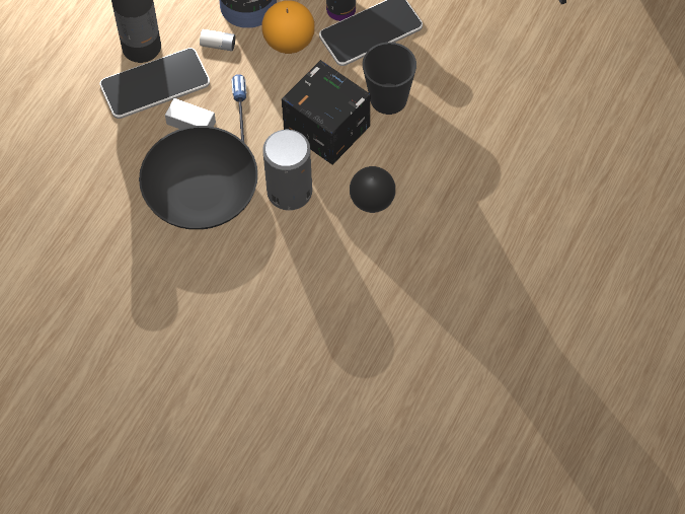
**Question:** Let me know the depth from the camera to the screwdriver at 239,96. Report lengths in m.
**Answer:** 2.54 m

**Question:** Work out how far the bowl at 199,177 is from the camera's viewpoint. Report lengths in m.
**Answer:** 2.49 m

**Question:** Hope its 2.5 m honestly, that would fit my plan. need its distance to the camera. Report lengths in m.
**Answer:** 2.49 m

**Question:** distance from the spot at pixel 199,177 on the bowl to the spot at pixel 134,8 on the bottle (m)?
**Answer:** 0.26 m

